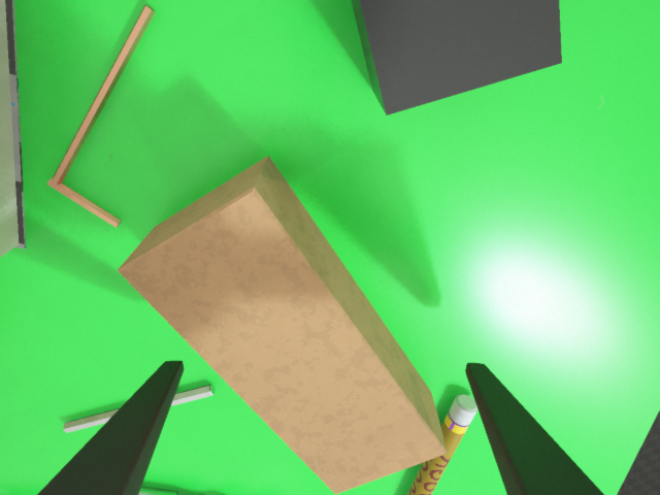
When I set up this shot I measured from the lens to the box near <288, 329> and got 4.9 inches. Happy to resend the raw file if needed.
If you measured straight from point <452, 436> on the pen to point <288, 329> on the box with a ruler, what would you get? 3.8 inches
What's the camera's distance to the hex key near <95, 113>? 4.8 inches
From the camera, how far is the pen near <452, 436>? 6.9 inches
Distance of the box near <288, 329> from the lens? 4.9 inches
